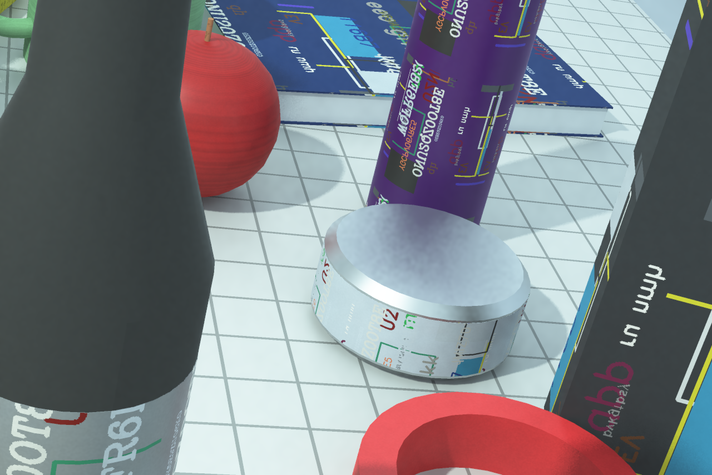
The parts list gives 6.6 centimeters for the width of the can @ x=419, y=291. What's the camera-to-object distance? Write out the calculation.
True size ≈ 6.6 cm (given)
Endpoints: (318, 264), (520, 320)
Apparent size = √((520 - 318)² + (320 - 264)²) = 210 px
Focal length ≈ 1400 px
Distance from the camera = focal length × true size / apparent size = 1400 × 6.6 / 210 = 44.0 cm
